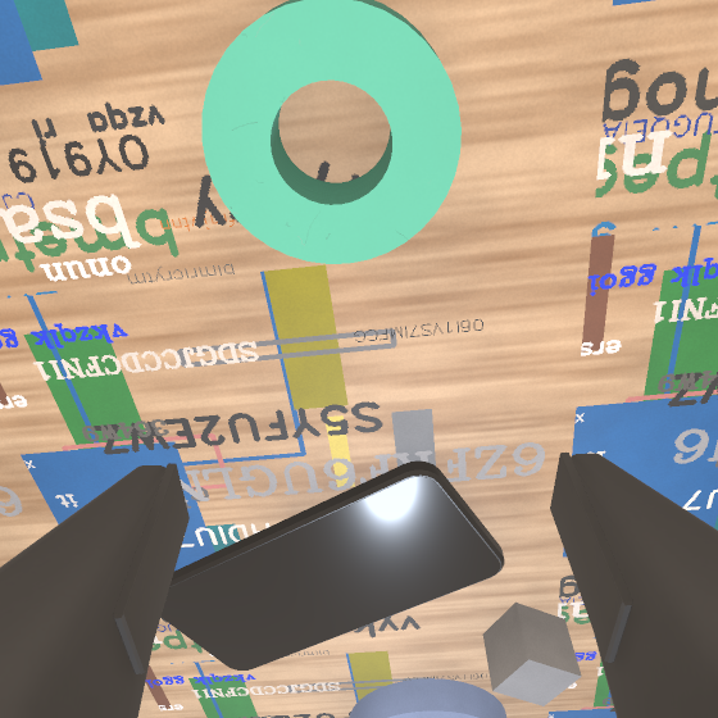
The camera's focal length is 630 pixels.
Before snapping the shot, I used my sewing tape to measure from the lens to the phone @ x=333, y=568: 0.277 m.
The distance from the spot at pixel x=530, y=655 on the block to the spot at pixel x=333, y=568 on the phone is 0.095 m.
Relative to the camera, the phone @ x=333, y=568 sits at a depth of 0.277 m.
